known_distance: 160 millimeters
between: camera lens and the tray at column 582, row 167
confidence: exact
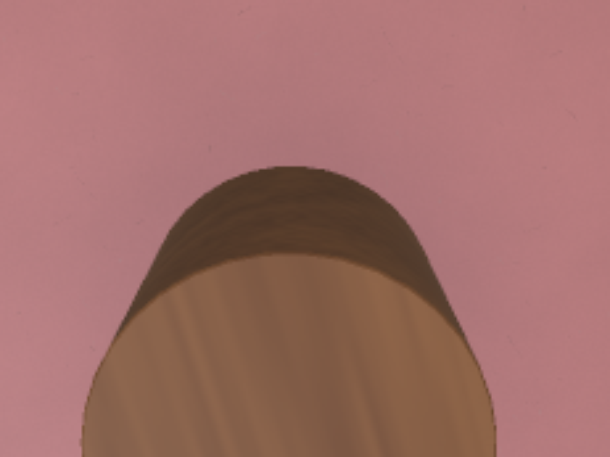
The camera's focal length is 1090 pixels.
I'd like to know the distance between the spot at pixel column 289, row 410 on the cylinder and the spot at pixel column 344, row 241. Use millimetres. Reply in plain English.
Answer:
19 millimeters
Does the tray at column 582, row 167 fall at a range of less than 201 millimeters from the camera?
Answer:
Yes.
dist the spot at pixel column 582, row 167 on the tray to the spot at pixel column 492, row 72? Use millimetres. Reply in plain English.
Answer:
I get 19 millimeters.
